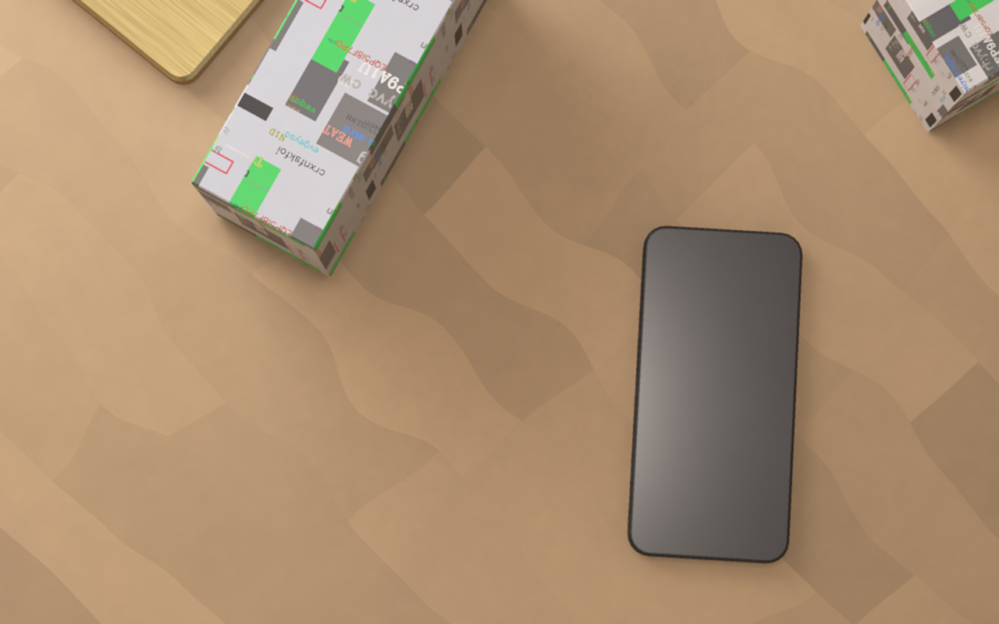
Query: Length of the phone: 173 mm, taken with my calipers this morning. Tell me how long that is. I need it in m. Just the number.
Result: 0.173
